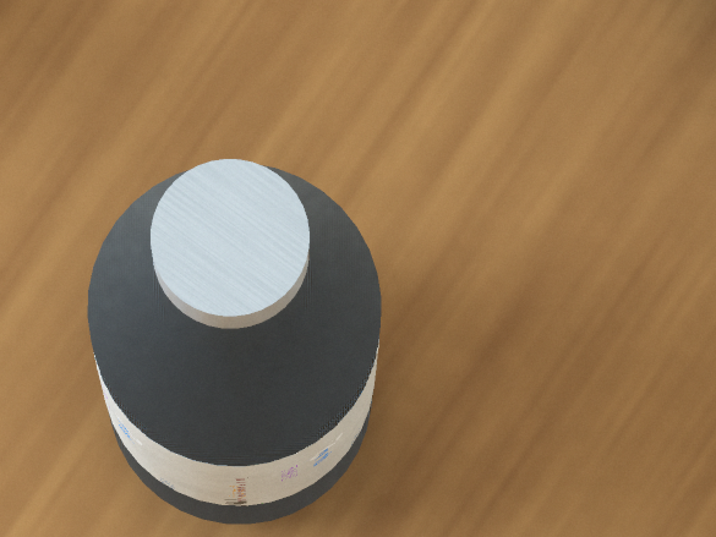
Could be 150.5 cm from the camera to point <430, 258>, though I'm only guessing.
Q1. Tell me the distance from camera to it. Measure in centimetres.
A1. ~134 cm

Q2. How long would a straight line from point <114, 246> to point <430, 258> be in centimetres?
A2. ~16.3 cm

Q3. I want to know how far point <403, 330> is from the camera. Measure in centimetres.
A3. ~133.8 cm

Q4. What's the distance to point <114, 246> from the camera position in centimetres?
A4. ~119.1 cm

